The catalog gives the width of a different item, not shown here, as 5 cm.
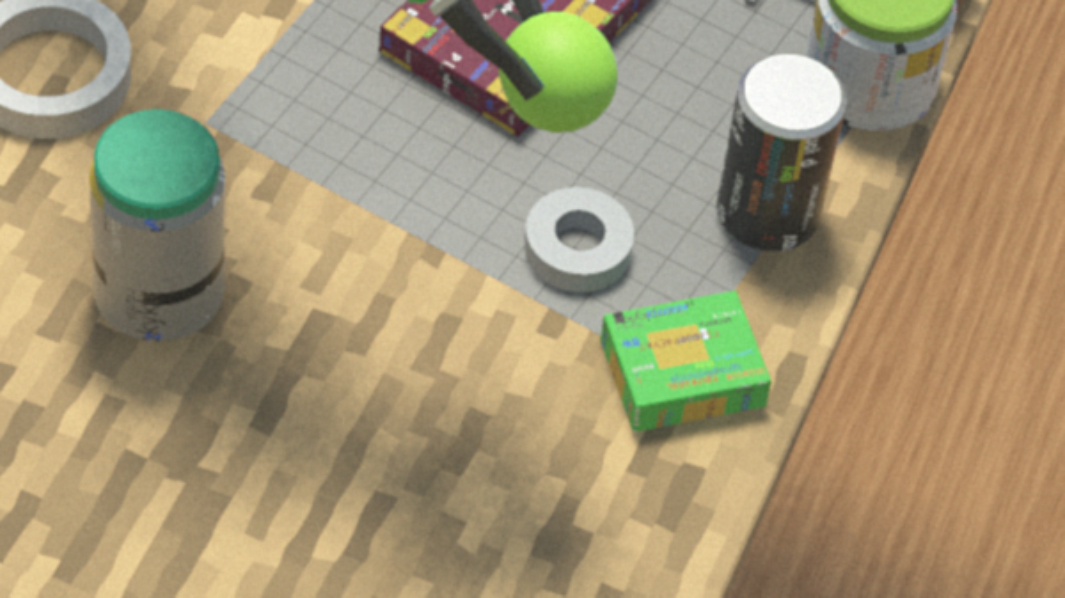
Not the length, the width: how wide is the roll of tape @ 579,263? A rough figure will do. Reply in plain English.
Width-wise, the roll of tape @ 579,263 comes in at 7 cm.

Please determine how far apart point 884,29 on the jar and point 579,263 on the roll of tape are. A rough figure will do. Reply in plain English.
A string stretched from point 884,29 on the jar to point 579,263 on the roll of tape would measure 24 cm.

